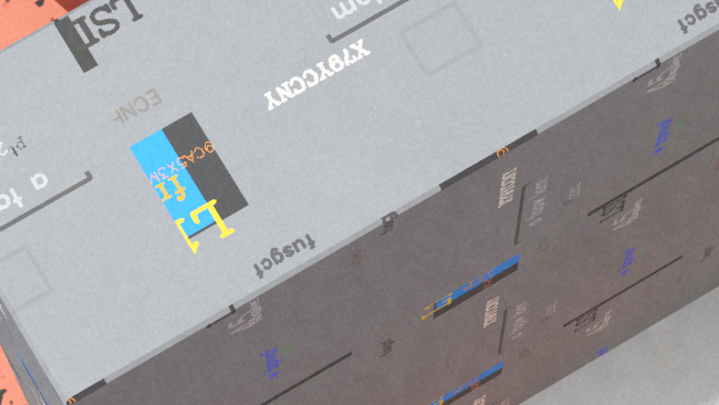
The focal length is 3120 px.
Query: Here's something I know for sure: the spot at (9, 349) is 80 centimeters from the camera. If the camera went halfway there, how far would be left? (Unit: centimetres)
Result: 40 centimeters.
